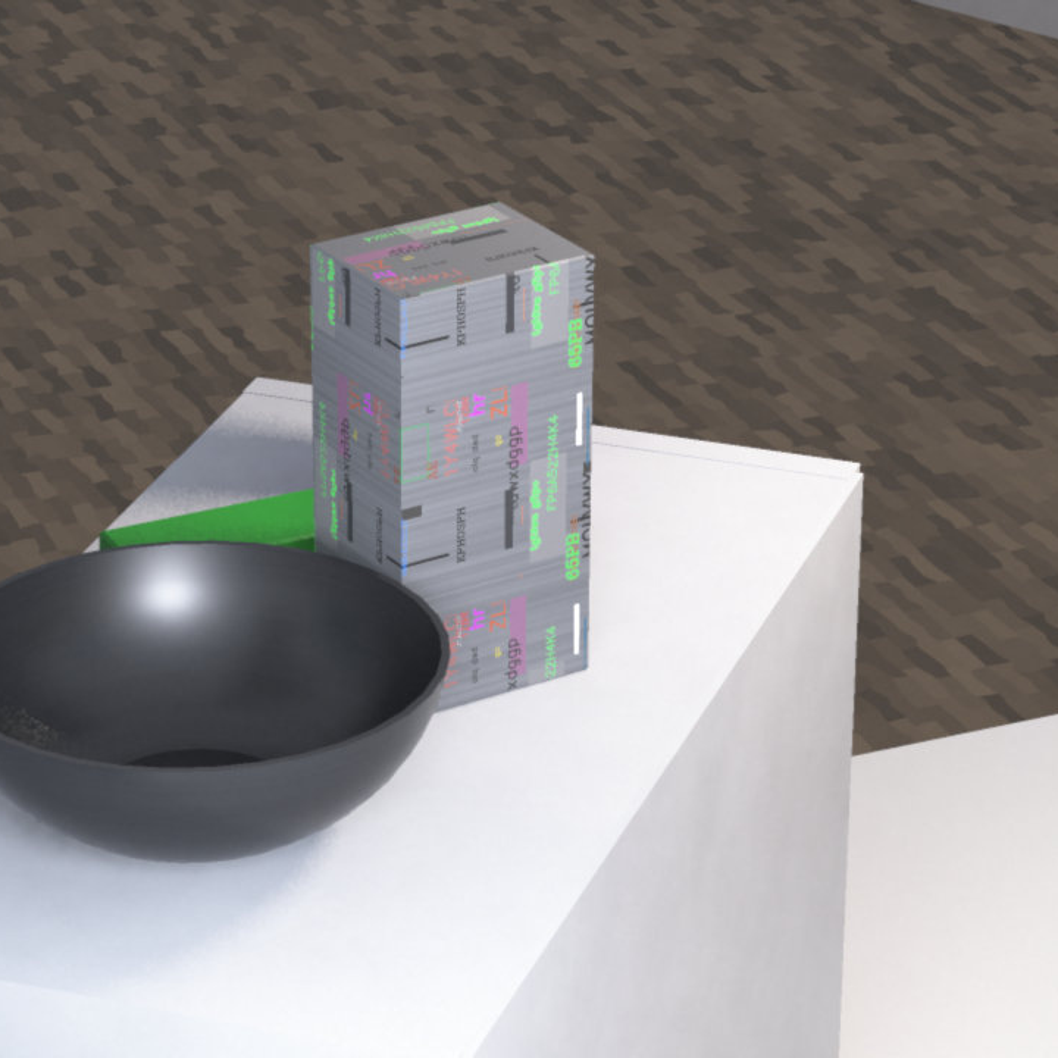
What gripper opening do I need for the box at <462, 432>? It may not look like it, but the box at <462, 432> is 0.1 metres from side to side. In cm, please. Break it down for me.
Actual size = 10.0 cm (given)
There's nothing to calculate: the width is 10.0 cm.
